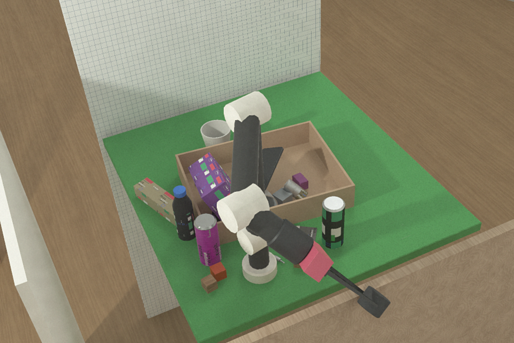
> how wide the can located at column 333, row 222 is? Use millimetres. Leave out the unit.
50
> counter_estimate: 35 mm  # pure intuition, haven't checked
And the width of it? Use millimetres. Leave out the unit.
50
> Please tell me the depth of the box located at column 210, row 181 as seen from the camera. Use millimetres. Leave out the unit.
1571
